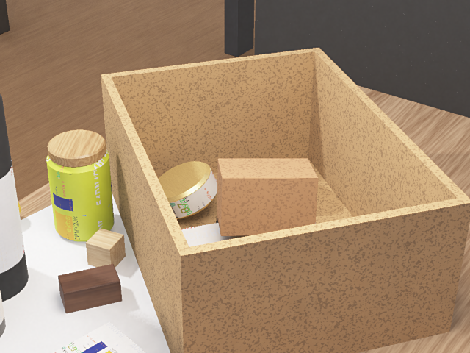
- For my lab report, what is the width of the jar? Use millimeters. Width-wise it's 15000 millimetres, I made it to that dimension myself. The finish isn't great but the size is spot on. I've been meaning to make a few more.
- It looks closer to 73 millimetres, so I'd double-check that 15000 millimetres.
